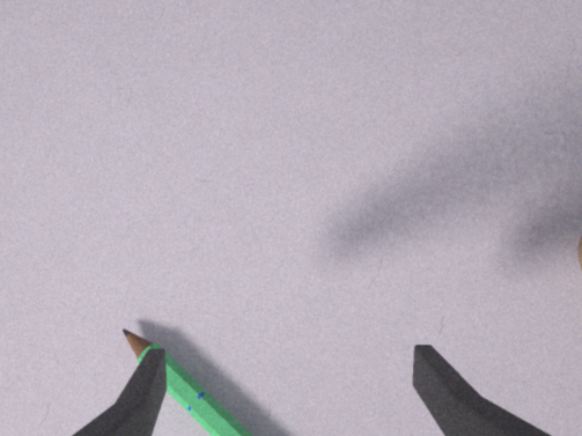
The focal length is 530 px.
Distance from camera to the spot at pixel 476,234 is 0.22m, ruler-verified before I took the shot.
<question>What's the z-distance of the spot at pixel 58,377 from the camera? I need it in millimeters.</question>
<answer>~203 millimeters.</answer>
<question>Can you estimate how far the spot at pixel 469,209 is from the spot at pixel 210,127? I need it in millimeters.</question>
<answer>~118 millimeters.</answer>
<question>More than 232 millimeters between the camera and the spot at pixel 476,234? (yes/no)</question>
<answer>No.</answer>
